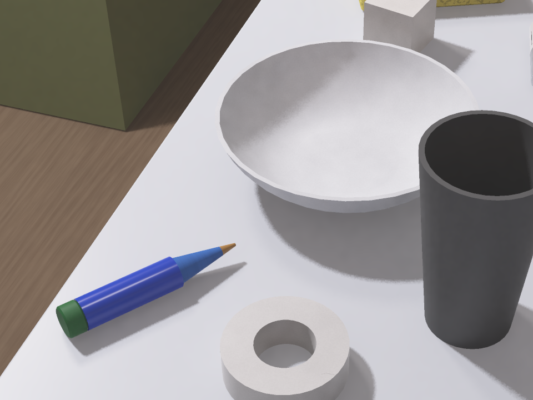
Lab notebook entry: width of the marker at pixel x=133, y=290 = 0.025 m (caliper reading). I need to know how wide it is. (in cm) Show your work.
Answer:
Real span = 2.5 cm (as stated)
No estimate is needed, so the answer is 2.5 cm.
